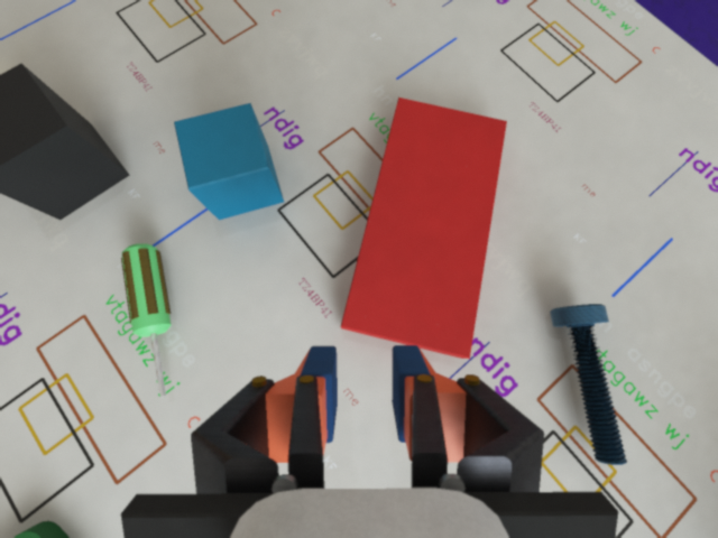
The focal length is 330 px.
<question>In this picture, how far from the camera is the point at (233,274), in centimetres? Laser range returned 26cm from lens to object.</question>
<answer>26 cm.</answer>
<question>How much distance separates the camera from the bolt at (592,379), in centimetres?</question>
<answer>About 22.5 cm.</answer>
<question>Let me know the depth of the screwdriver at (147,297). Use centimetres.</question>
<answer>About 23.1 cm.</answer>
